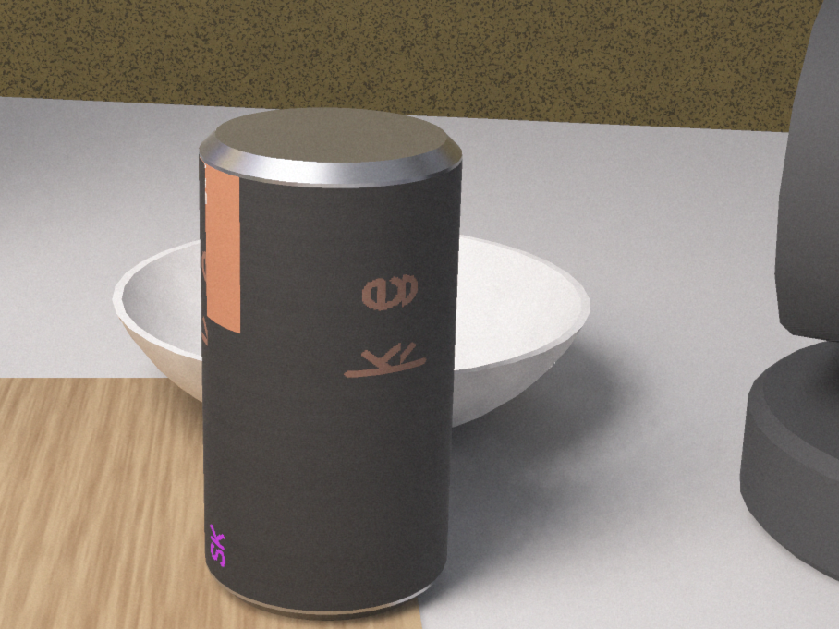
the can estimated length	13 centimeters
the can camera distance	41 centimeters
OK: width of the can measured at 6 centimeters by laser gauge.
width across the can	6 centimeters
